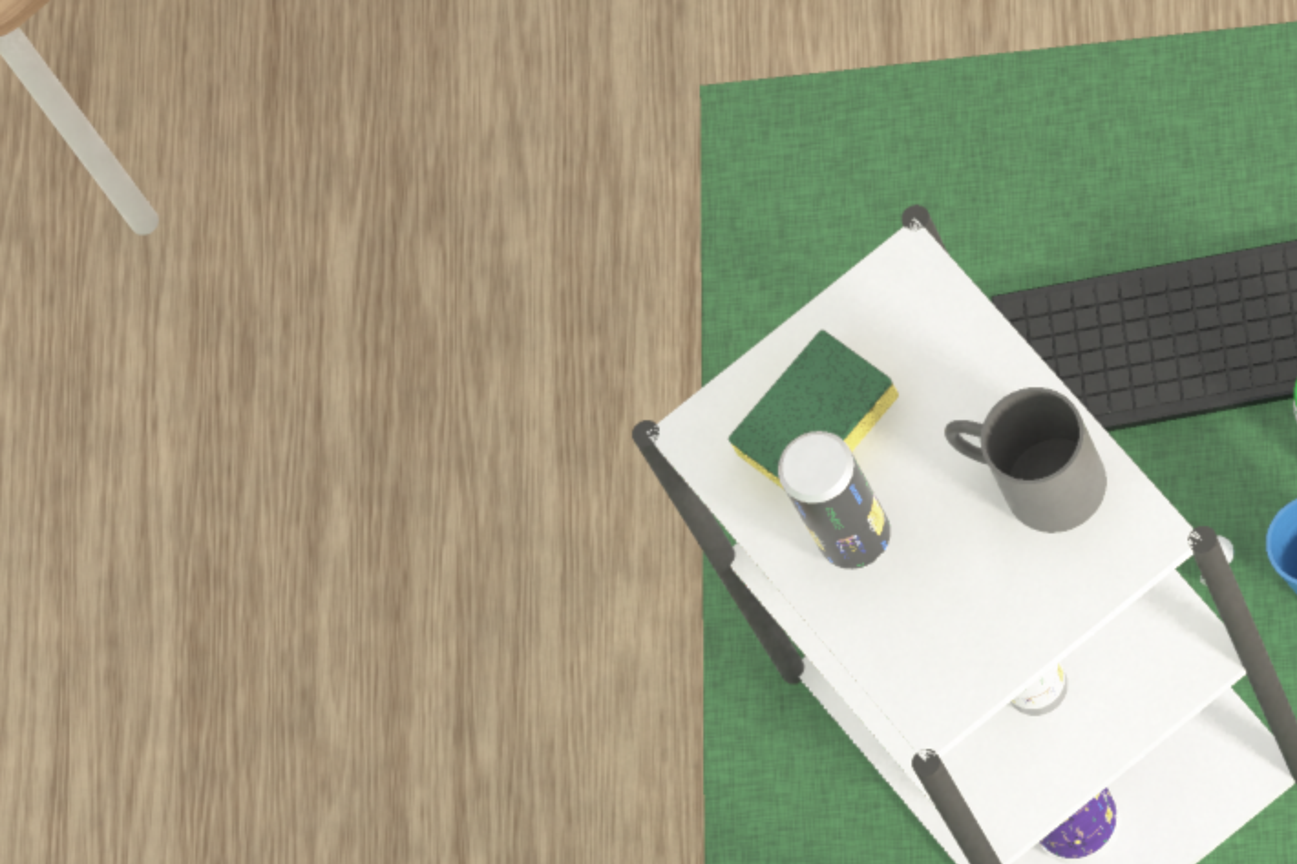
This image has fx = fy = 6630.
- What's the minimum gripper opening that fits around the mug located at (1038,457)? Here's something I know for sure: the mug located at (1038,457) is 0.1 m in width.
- 0.1 m
